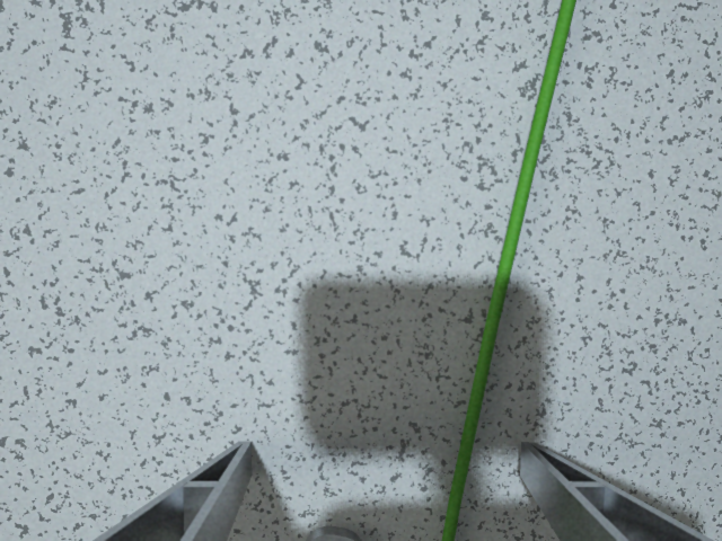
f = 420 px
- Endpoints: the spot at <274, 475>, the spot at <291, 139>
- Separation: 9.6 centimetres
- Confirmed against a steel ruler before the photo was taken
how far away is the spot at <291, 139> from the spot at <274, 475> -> 9.6 centimetres
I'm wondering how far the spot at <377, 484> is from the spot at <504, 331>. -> Roughly 5.9 centimetres
